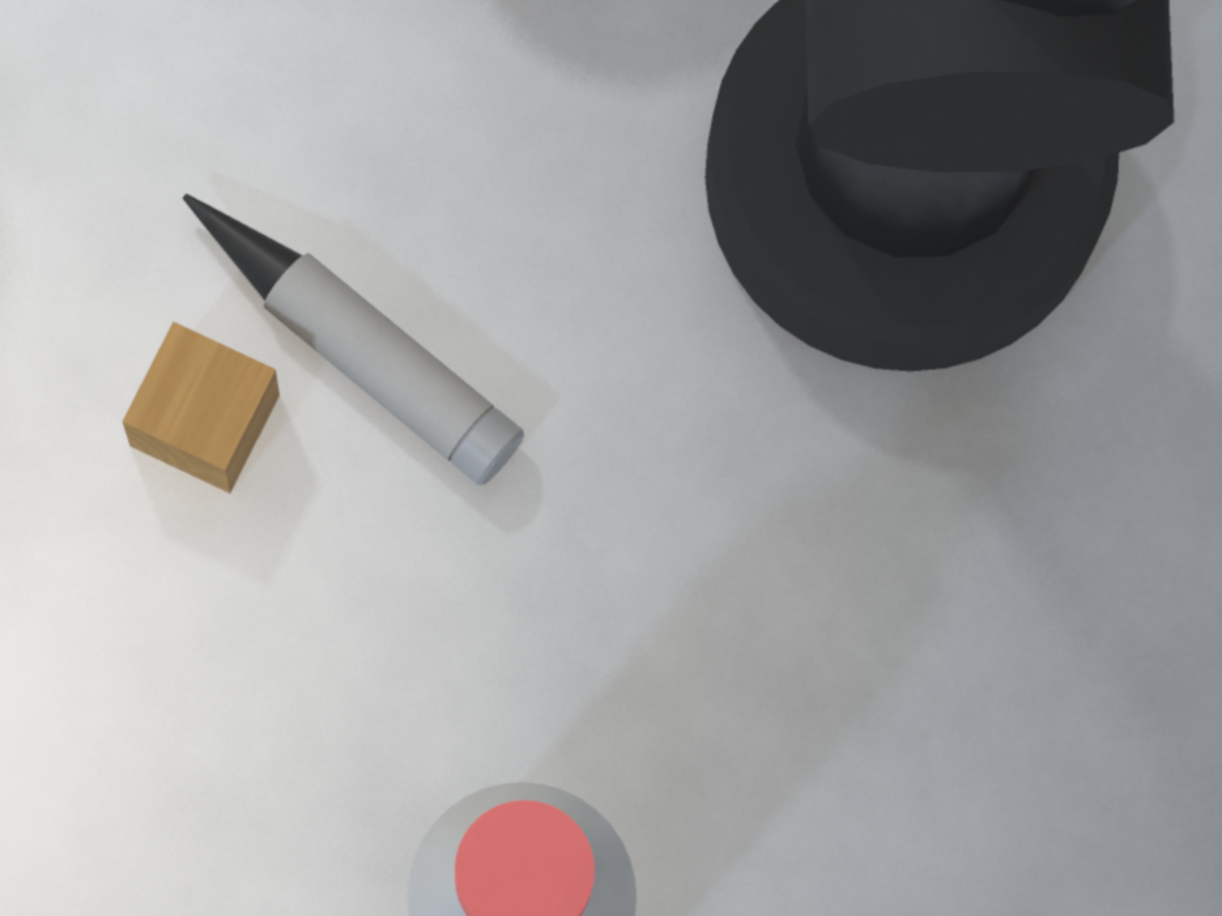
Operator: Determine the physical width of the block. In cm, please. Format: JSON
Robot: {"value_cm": 3.2}
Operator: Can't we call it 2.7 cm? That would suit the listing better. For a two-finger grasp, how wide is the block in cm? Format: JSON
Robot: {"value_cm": 3.2}
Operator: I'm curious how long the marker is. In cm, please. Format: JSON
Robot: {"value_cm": 10.7}
